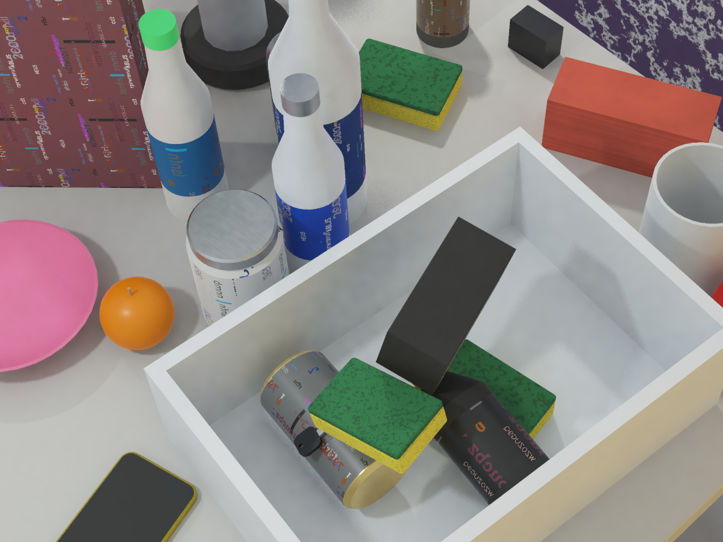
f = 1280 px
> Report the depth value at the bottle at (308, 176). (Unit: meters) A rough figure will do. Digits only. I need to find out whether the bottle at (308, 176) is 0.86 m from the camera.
1.03
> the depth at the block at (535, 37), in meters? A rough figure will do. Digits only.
1.27
